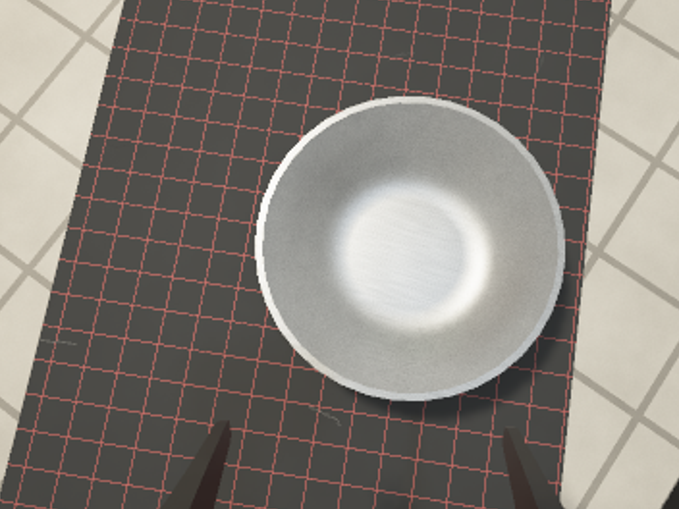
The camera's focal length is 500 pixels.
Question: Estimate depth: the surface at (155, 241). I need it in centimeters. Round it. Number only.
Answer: 26

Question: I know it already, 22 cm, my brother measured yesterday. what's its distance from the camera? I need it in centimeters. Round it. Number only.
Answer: 22

